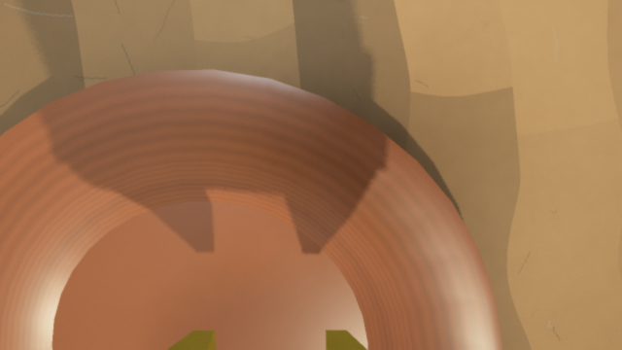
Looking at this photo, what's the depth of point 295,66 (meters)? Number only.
0.146
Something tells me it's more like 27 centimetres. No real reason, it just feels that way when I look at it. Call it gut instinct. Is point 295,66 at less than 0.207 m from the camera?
yes
